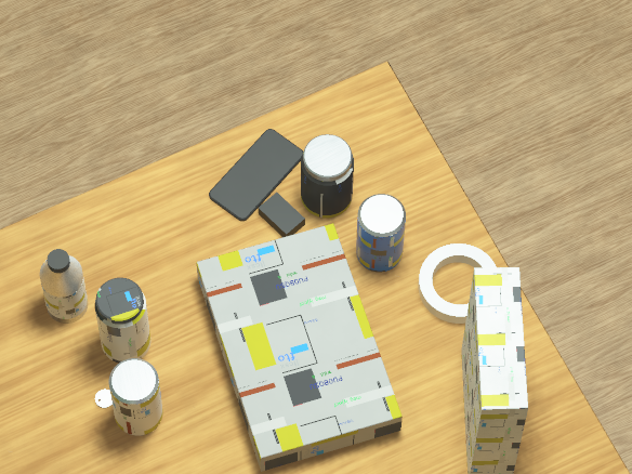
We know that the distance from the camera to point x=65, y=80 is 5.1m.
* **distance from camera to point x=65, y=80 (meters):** 5.1
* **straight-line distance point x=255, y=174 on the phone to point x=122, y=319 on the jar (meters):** 0.42
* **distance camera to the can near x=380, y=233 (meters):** 3.87
